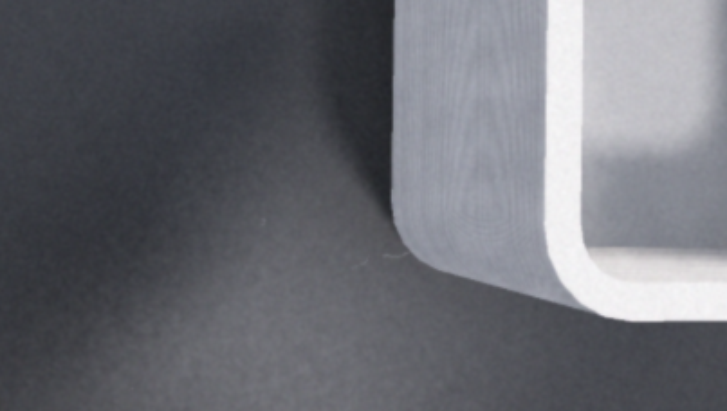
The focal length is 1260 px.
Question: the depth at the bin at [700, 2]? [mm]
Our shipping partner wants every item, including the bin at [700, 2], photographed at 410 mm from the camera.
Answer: 298 mm

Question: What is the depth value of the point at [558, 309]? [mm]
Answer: 294 mm

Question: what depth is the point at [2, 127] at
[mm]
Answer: 253 mm

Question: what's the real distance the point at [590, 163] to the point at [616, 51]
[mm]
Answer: 26 mm

